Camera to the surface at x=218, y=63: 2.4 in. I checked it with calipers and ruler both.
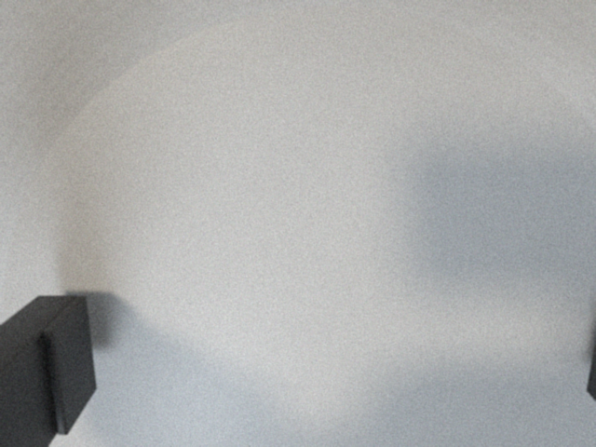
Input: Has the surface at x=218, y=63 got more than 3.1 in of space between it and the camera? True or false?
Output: false
